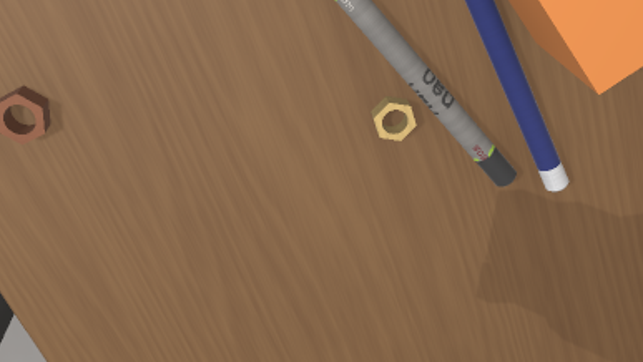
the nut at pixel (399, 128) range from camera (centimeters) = 25.5
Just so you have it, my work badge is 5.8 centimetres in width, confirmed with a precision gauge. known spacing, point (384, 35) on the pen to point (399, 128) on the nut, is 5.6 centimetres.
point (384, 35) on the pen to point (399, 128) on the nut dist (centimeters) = 5.6
